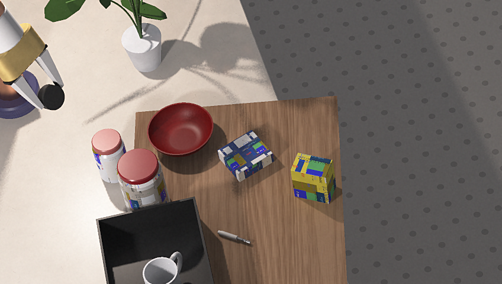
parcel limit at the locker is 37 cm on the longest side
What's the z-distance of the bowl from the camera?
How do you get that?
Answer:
Physical size ≈ 13.7 cm
Edge pixels: (147, 129), (212, 129)
Size in the image = 212 − 147 = 65 px
Focal length ≈ 1650 px
Depth = focal length × physical size ÷ size in the image = 1650 × 13.7 ÷ 65 = 347.8 cm
